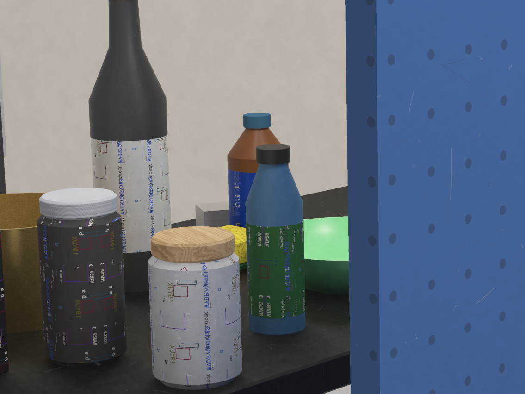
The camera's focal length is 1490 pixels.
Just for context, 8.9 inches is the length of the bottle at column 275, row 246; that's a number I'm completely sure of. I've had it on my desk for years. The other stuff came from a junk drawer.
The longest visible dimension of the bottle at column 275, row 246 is 8.9 inches.
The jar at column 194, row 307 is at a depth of 61 inches.
